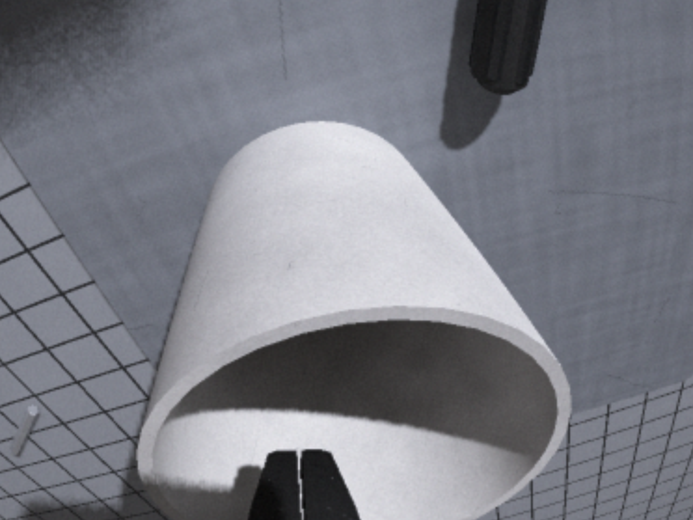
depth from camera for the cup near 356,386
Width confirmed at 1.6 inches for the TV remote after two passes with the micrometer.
7.4 inches

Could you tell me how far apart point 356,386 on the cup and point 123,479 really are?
5.8 inches

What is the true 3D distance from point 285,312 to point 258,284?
0.5 inches

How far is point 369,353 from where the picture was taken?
7.6 inches

